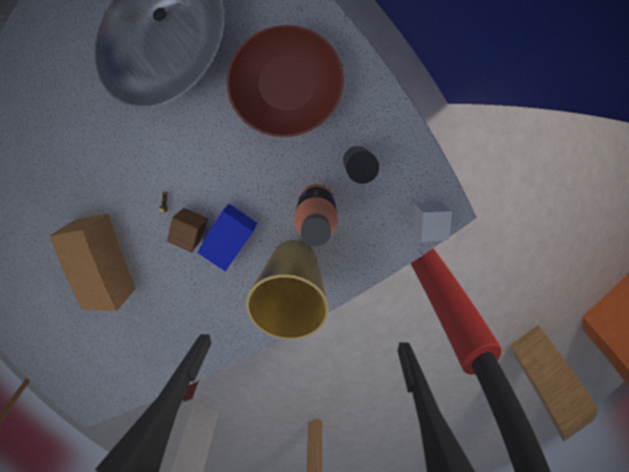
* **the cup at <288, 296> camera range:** 0.392 meters
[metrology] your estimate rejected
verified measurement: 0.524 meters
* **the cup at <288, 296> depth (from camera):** 0.524 meters
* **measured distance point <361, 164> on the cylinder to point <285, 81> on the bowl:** 0.18 meters
